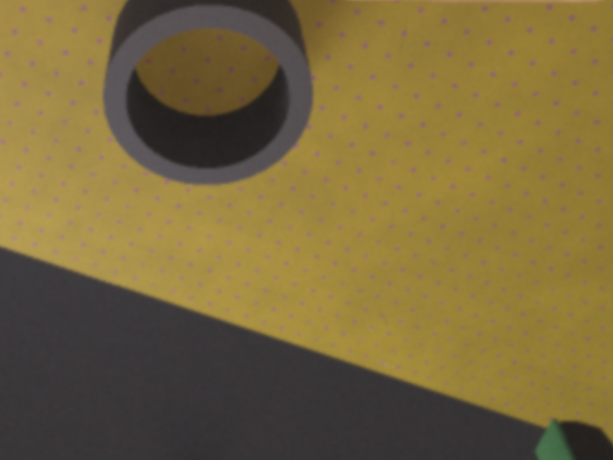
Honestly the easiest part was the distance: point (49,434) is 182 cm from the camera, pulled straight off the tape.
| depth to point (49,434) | 182 cm. |
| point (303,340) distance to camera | 50 cm. |
